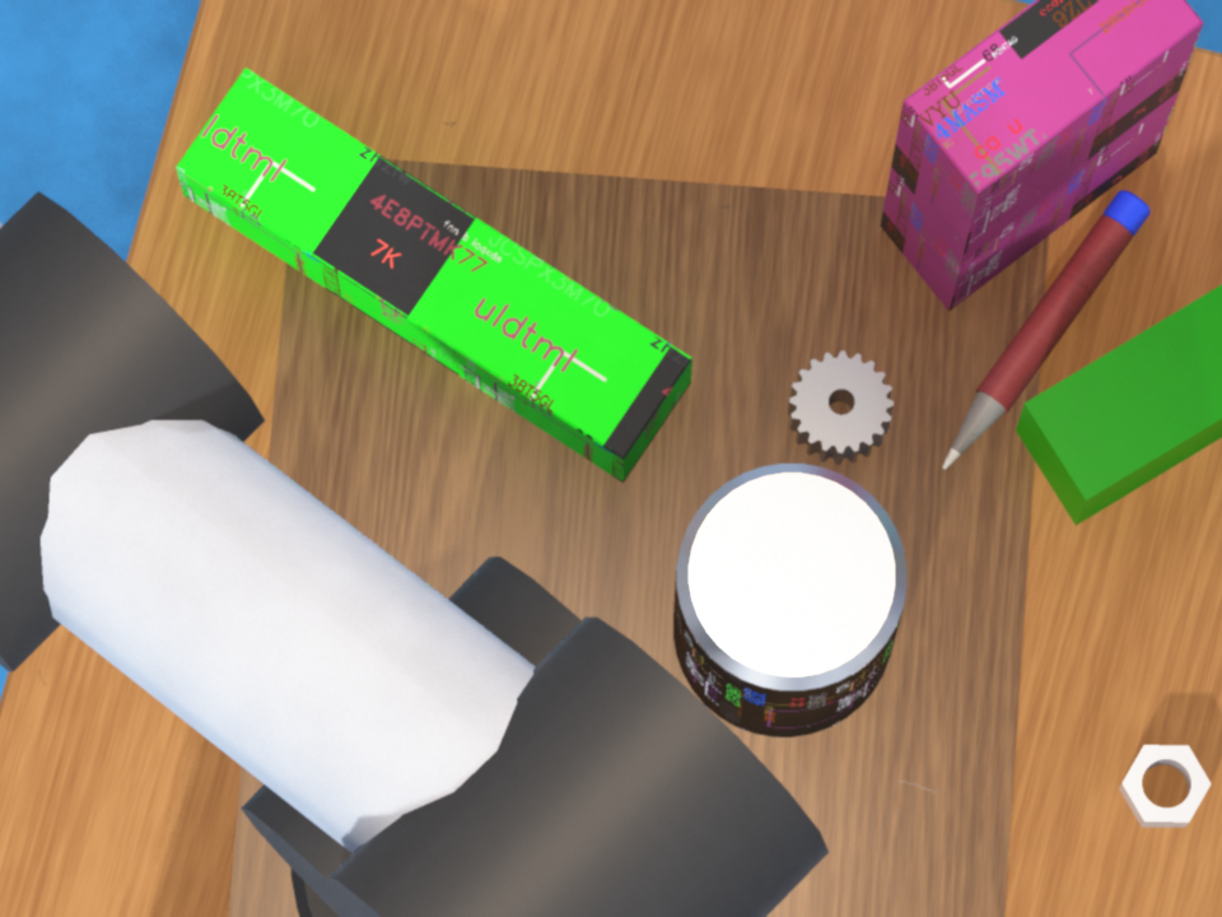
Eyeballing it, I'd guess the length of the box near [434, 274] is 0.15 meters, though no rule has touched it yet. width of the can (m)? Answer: 0.07 meters.
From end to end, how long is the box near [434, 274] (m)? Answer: 0.18 meters.
